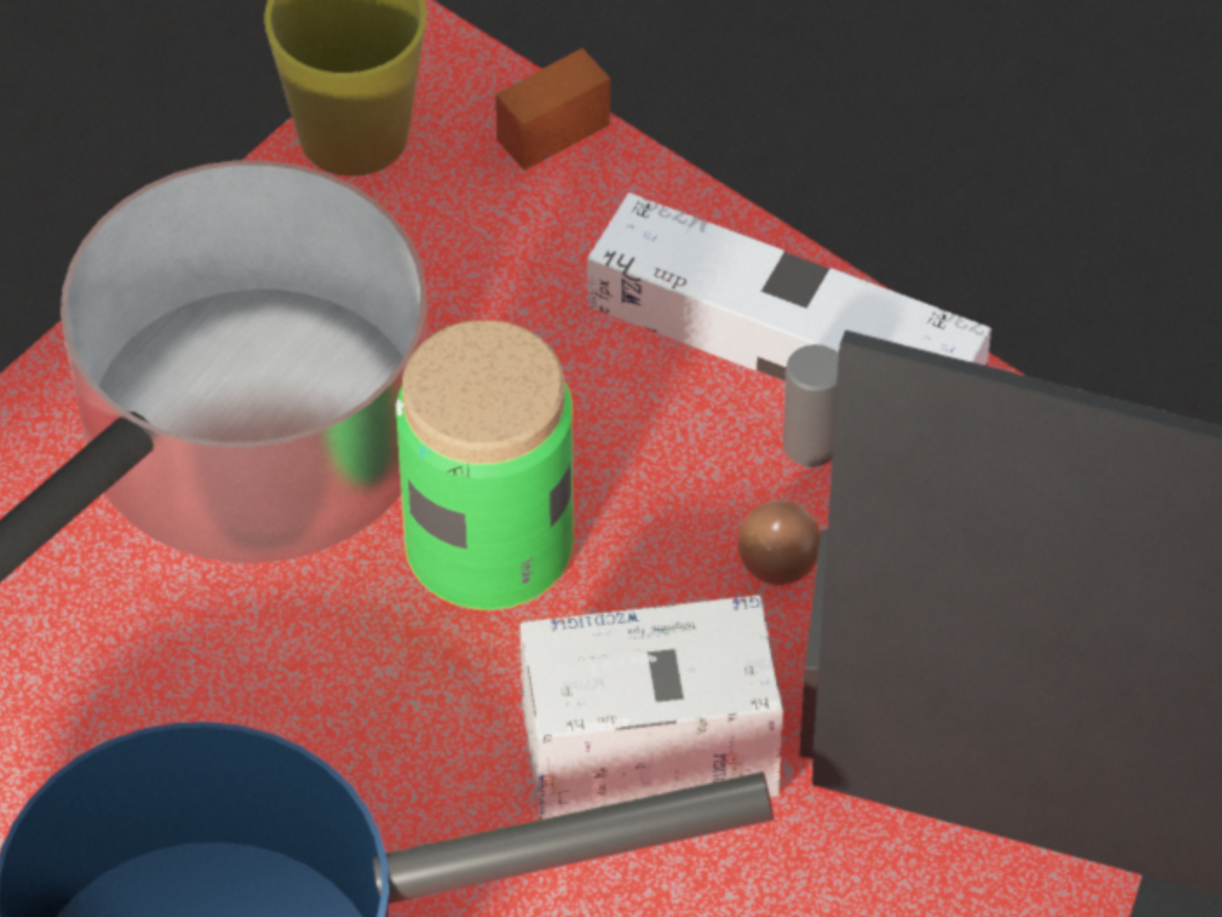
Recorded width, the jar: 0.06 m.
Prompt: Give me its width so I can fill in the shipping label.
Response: It's 0.06 m.

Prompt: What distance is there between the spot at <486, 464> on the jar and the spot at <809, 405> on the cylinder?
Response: I get 0.14 m.

